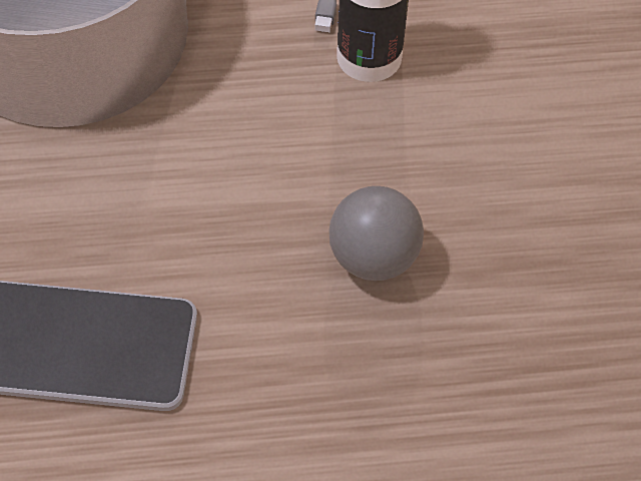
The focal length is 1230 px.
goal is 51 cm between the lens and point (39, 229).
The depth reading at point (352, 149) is 80.5 cm.
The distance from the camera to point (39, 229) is 77 cm.
